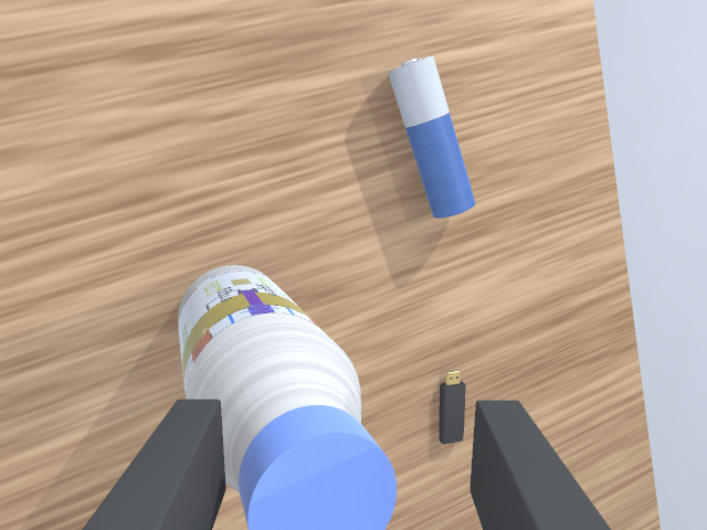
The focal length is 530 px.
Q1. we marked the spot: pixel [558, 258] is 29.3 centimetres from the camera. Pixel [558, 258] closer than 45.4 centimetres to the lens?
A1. Yes

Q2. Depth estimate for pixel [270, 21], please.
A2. About 22.3 centimetres

